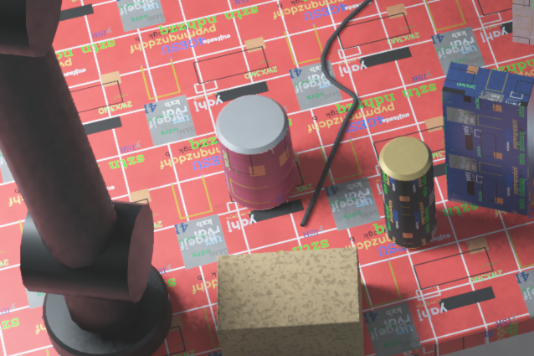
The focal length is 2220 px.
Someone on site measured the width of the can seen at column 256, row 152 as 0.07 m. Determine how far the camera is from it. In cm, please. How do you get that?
Real size = 7.0 cm (as stated)
Opposite edges: (222, 159), (291, 145)
Size in pixels = sqrt((291 - 222)^2 + (159 - 145)^2) = 70 px
Depth = focal length * real size / size in pixels = 2220 * 7.0 / 70 = 222.0 cm
